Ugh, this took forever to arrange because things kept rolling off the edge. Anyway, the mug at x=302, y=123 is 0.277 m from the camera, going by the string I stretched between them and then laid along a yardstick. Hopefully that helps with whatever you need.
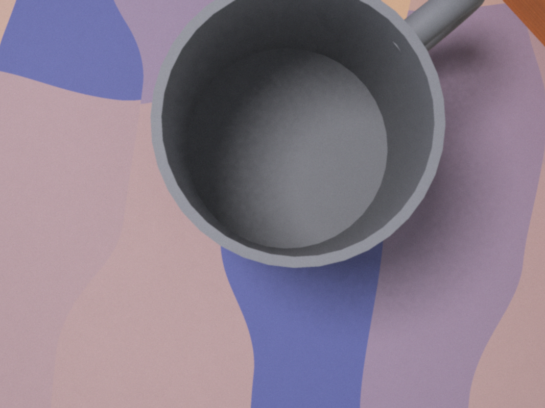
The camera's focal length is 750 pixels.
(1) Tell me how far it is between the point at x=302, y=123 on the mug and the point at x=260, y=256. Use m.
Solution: 0.088
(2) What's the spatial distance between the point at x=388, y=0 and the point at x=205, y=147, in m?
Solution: 0.089
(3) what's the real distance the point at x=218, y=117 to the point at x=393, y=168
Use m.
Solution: 0.067
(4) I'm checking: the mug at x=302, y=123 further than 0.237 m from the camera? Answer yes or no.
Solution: Yes.
